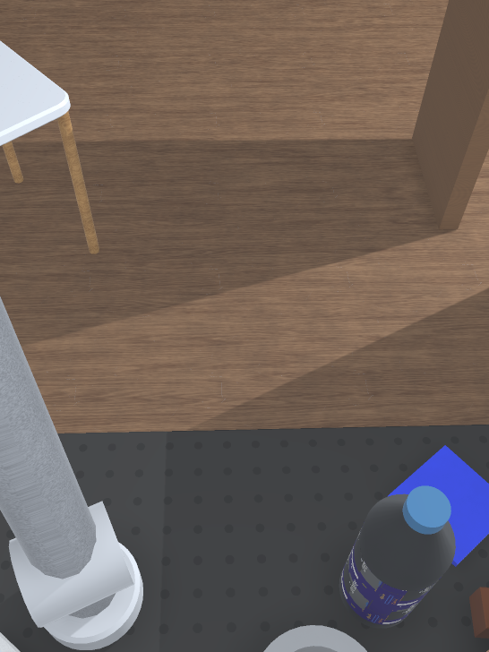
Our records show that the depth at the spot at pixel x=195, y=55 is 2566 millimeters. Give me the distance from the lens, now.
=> 2566 millimeters
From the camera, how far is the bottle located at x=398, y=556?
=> 518 millimeters
